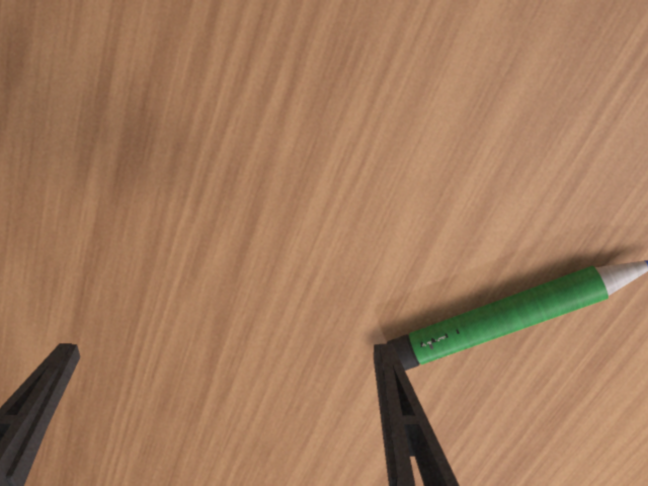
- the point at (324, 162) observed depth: 18 cm
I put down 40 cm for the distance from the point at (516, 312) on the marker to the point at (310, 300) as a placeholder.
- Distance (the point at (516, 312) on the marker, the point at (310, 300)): 6.9 cm
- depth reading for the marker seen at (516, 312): 19.8 cm
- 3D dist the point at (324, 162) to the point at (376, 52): 3.5 cm
